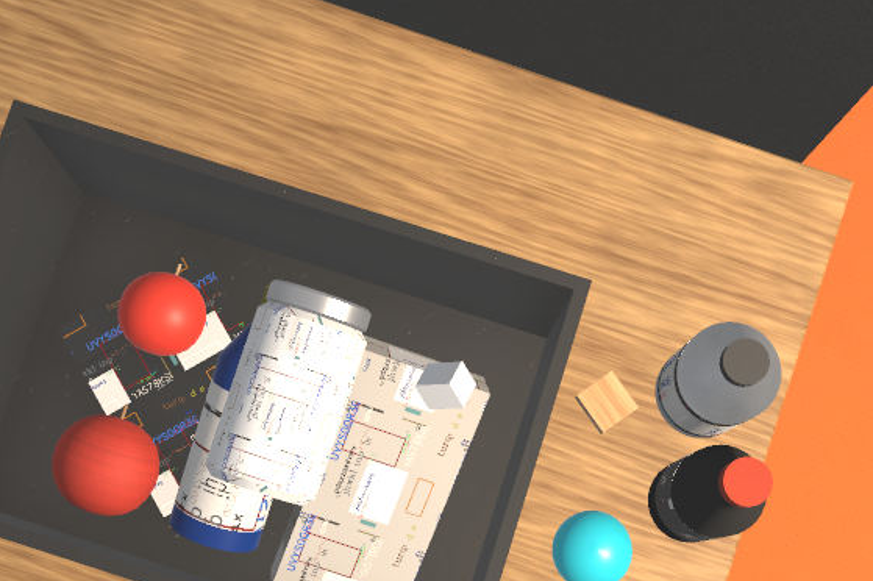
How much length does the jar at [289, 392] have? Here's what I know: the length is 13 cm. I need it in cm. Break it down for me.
True span = 13.0 cm, as given
So the length is 13.0 cm.
